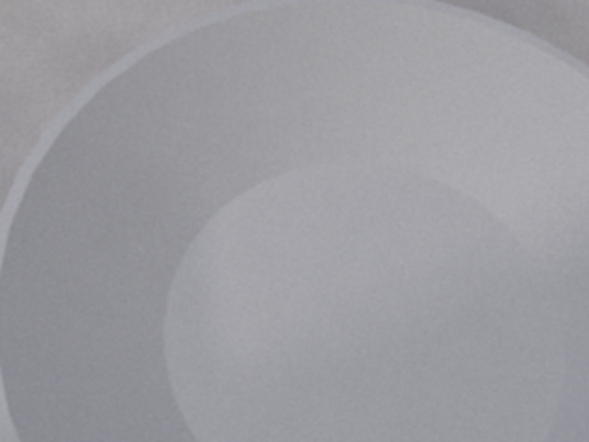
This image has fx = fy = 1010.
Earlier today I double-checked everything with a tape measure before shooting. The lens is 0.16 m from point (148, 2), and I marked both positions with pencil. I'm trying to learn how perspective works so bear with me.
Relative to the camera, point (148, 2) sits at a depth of 0.16 m.
